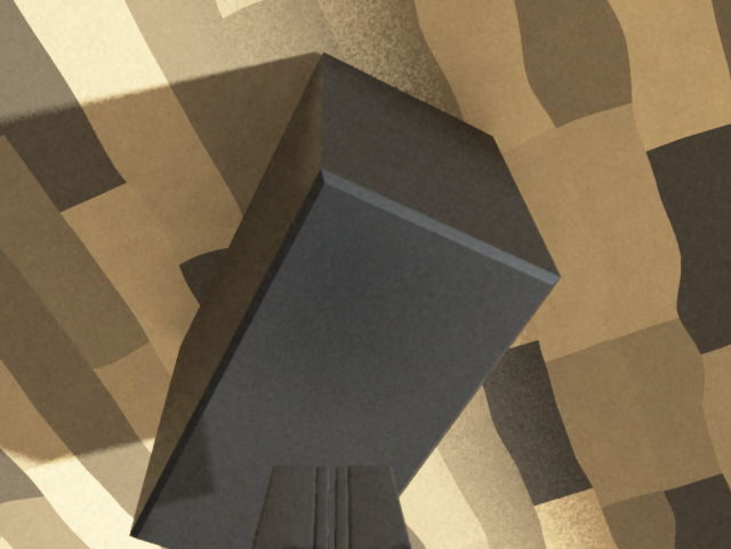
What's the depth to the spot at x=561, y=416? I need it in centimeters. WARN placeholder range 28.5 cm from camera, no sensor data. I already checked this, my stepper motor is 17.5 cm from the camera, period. ~24.4 cm
